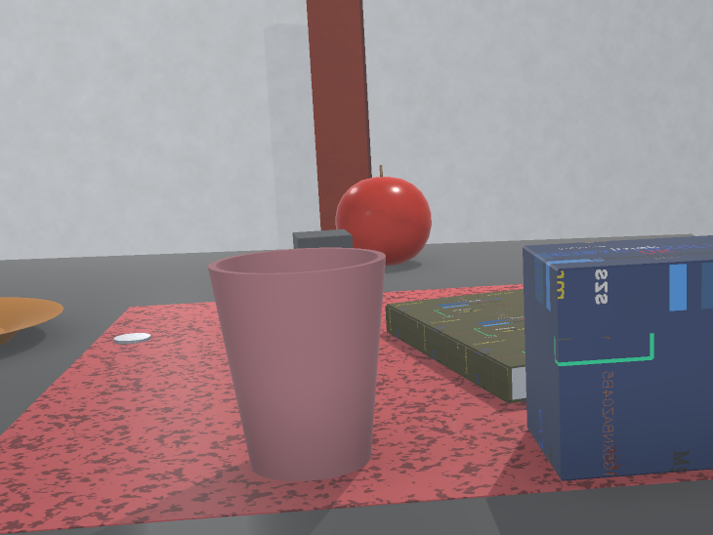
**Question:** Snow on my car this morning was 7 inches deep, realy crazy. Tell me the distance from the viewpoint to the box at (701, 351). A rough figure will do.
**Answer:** The camera is separated from the box at (701, 351) by 15 inches.

